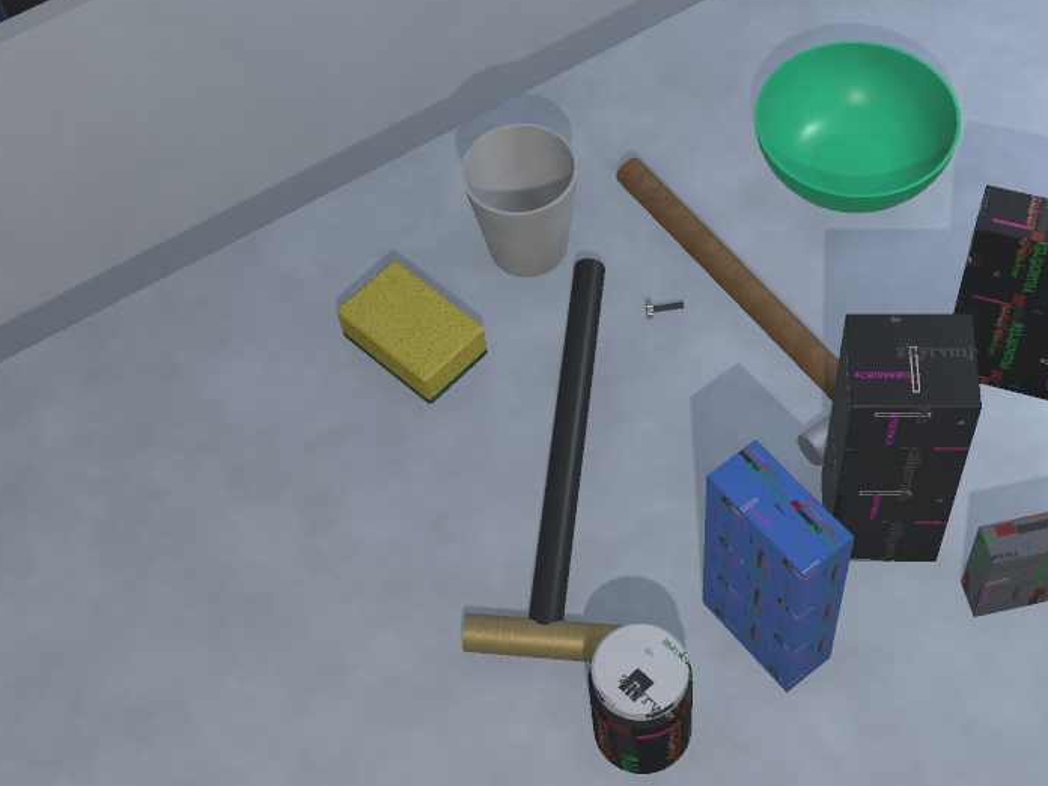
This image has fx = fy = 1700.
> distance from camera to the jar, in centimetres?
105 cm
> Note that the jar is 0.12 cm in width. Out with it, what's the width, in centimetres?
That 0.12 cm doesn't fit this picture. I'd estimate 6.4 cm.
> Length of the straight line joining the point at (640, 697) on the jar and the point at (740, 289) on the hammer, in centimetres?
38.7 cm
